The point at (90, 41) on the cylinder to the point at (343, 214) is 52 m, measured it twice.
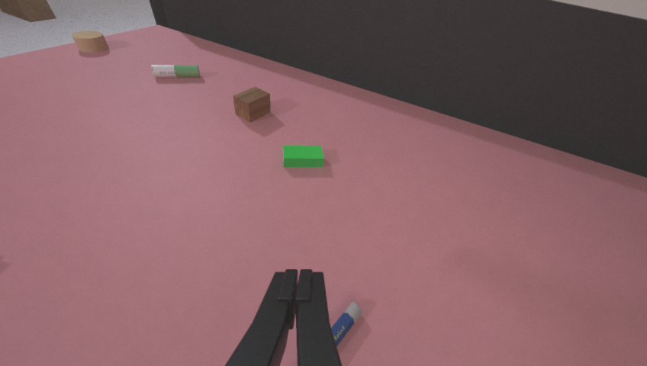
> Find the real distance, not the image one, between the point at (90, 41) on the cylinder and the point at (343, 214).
52 m can't be right. It looks like about 51.8 cm.
